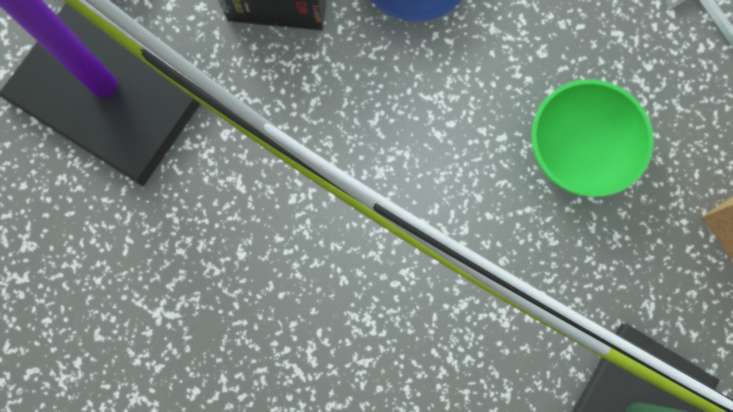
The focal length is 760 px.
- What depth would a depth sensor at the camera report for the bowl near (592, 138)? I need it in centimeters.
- approx. 54.1 cm
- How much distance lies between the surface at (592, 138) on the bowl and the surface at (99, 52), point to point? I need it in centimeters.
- approx. 35.8 cm
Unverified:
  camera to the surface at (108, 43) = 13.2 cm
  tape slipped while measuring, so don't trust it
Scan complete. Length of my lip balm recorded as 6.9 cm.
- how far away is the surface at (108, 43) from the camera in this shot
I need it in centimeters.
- approx. 54.6 cm
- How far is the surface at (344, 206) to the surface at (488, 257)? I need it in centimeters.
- approx. 10.7 cm
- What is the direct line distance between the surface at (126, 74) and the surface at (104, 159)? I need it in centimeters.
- approx. 6.4 cm
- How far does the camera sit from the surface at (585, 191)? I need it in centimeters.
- approx. 50.9 cm
